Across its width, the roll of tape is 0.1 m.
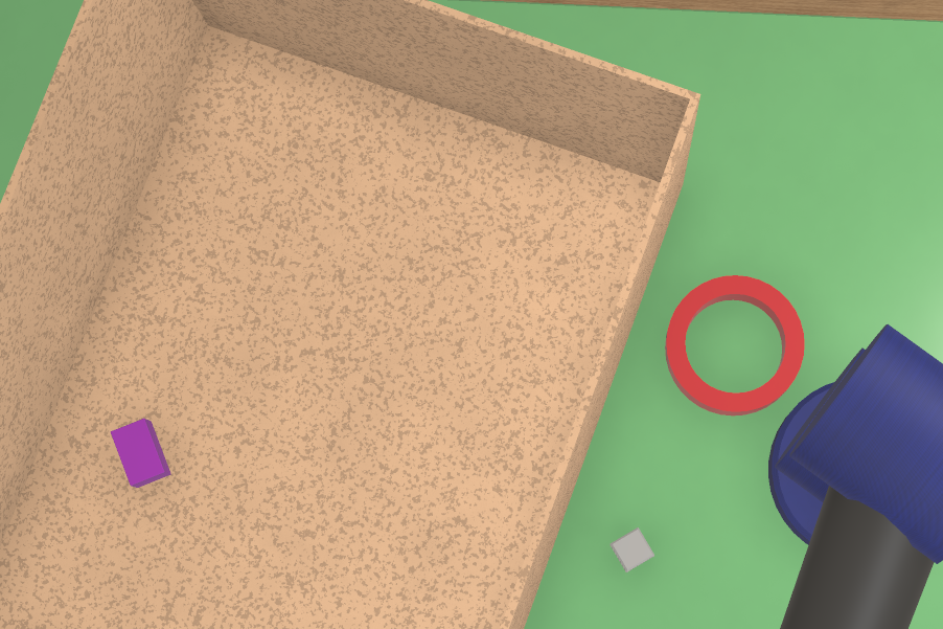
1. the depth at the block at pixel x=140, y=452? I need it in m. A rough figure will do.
1.1 m
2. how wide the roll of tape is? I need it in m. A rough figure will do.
0.1 m
